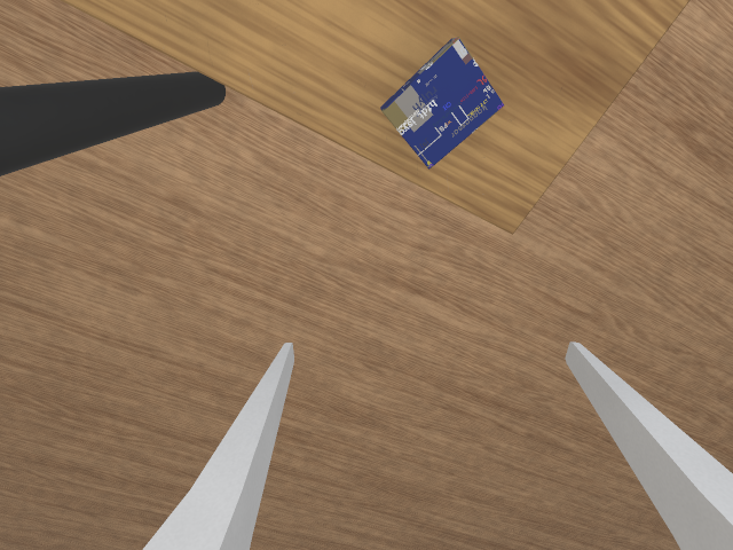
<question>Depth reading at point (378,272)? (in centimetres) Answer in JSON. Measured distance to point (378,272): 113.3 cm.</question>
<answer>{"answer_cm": 113.3}</answer>
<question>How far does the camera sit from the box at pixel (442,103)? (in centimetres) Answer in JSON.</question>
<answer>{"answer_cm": 25.9}</answer>
